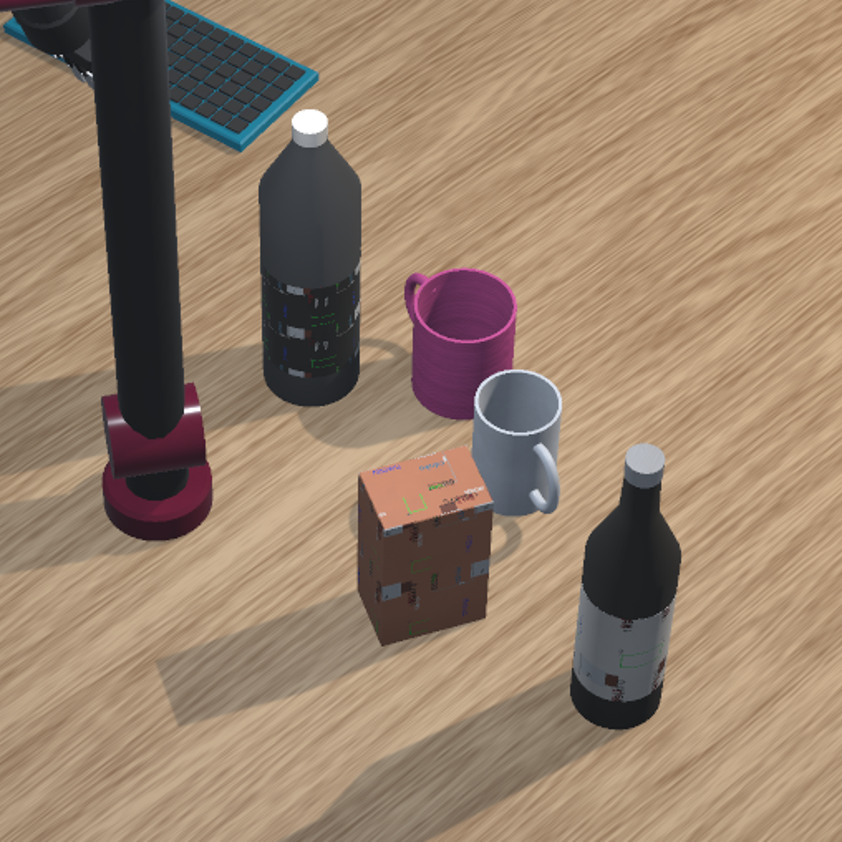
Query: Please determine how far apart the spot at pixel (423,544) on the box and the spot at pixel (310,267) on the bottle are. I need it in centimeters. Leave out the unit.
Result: 28
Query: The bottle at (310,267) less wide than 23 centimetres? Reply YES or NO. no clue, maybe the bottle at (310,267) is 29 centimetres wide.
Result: YES
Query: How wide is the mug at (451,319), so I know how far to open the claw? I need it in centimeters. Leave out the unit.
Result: 9
